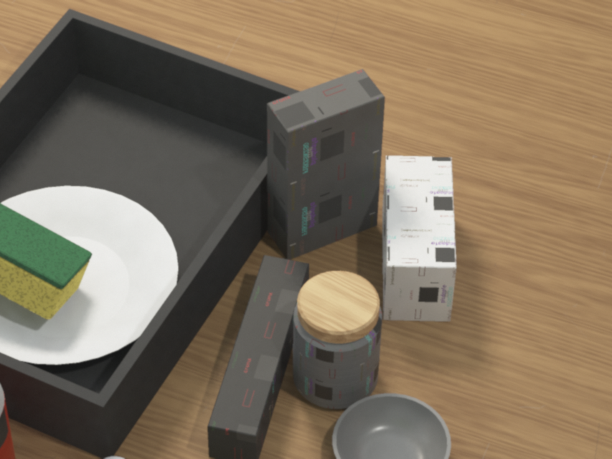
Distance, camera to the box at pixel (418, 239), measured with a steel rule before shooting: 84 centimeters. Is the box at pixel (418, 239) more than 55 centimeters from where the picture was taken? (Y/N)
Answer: Y.
